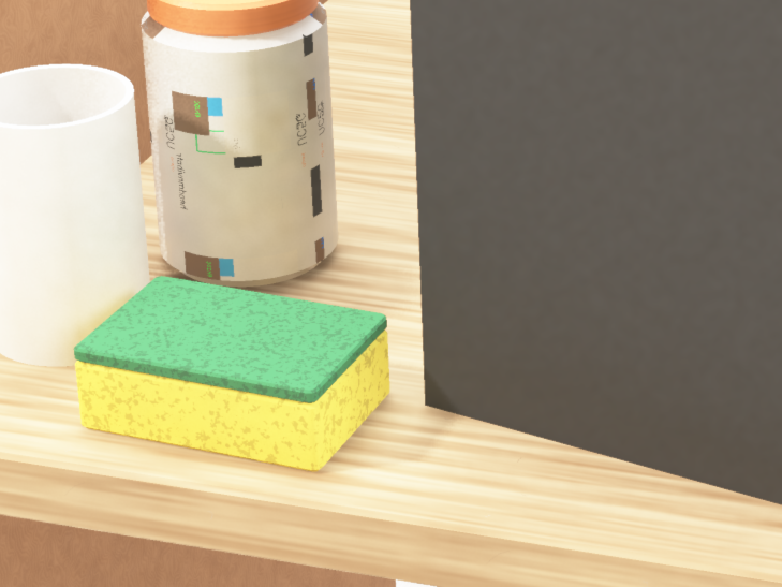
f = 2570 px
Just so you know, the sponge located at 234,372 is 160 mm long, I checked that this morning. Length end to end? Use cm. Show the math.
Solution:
Real size: about 16.0 cm (your figure)
There's nothing to calculate: the length is 16.0 cm.
